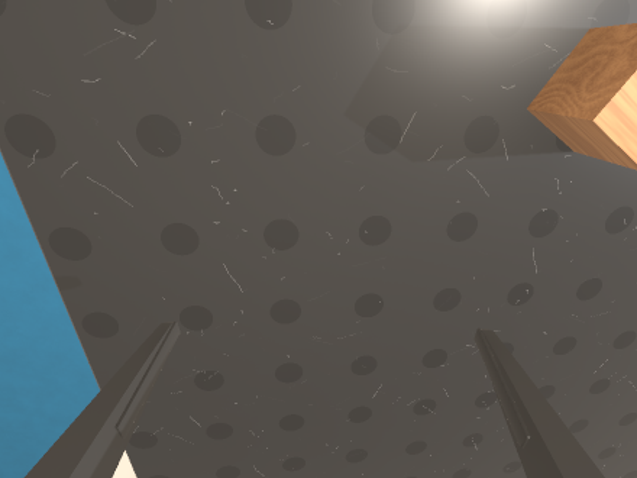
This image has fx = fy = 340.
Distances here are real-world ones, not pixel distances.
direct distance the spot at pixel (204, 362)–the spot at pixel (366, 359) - 3.7 inches
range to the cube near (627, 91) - 4.4 inches
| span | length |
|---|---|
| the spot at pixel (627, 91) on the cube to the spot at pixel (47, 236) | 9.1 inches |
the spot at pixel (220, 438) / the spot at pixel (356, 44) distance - 9.3 inches
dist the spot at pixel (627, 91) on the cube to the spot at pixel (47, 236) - 9.1 inches
